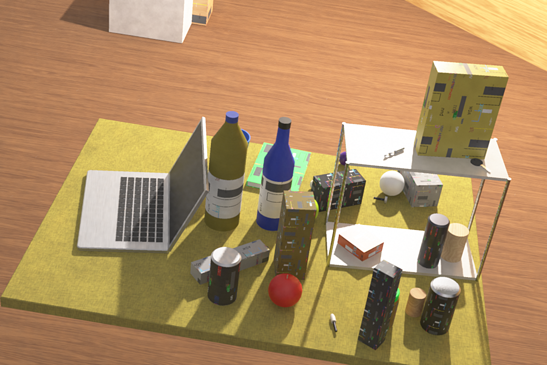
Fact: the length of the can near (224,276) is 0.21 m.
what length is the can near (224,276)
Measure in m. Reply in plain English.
That's given as 0.21 m.
